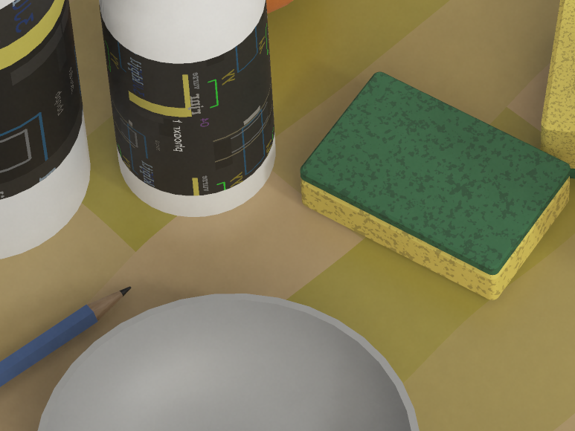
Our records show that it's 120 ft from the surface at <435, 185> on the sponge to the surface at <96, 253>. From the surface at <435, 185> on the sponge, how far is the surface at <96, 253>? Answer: That 120 ft doesn't fit this picture. I'd estimate 0.5 ft.
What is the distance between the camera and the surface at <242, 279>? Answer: 5.1 ft
